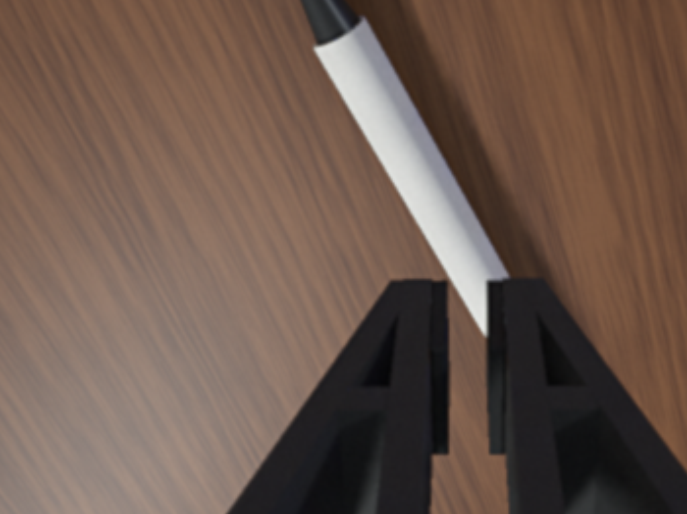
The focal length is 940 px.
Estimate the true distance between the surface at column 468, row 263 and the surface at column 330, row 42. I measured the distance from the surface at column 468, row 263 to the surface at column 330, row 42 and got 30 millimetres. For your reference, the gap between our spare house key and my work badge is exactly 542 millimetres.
30 millimetres
